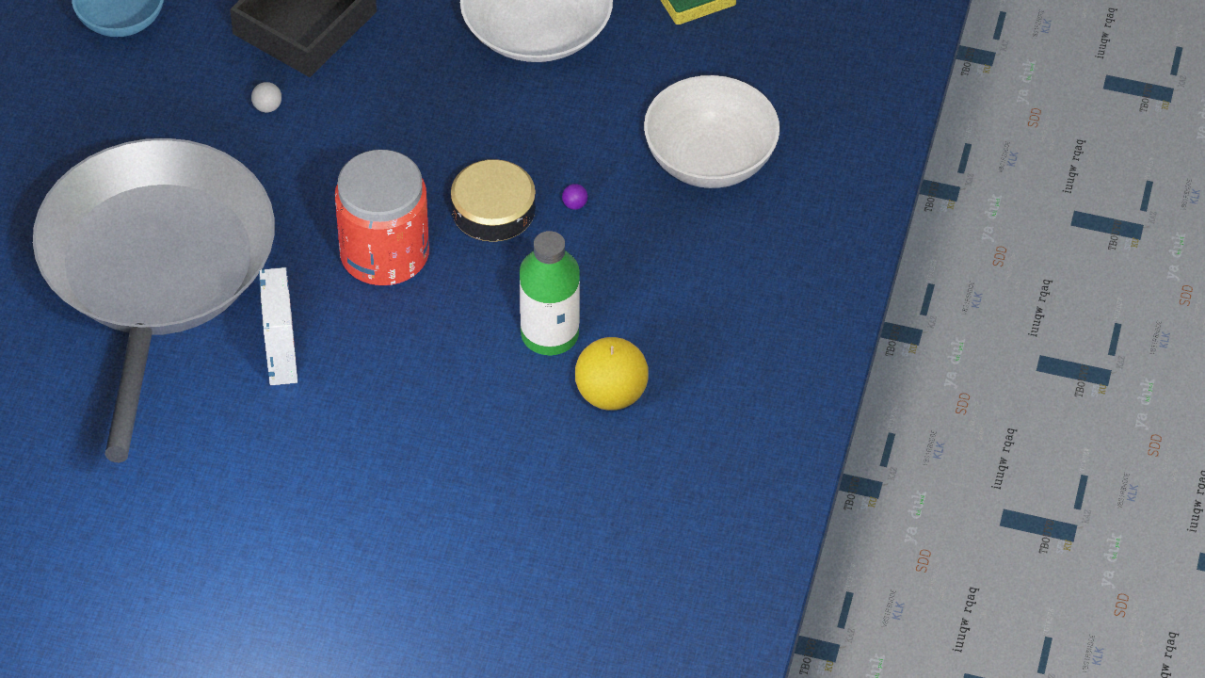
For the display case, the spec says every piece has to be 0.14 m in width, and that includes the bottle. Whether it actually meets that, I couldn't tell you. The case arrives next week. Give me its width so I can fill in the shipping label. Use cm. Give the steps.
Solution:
Depth ≈ 339.5 cm
Edge pixels: (520, 292), (578, 292)
Size in pixels = 578 − 520 = 58 px
Focal length ≈ 3510 px
True size = depth × size in pixels / focal length = 339.5 × 58 / 3510 = 5.6 cm
